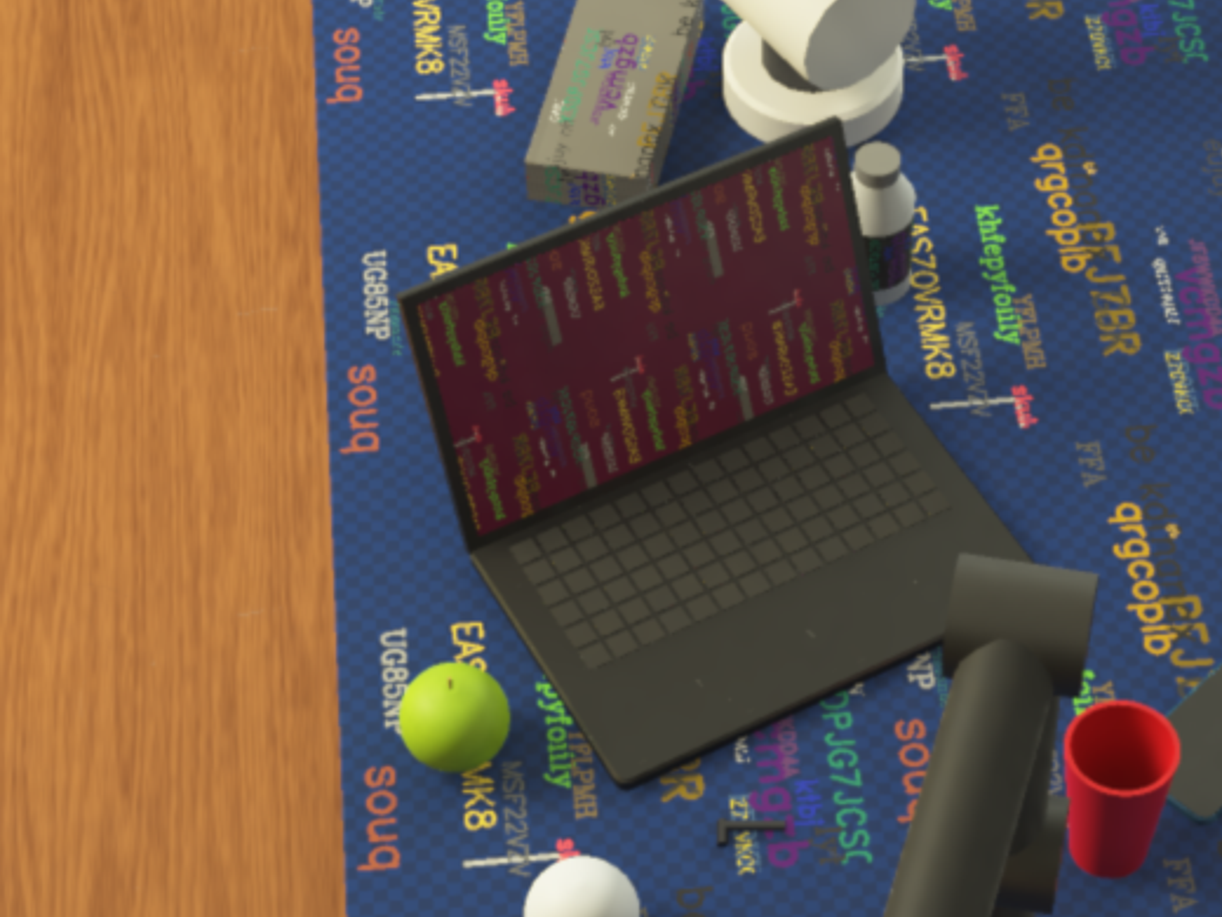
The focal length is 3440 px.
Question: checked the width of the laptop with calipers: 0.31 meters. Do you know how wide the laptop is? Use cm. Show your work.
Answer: Real size ≈ 31.0 cm (from the question)
No estimate is needed, so the answer is 31.0 cm.
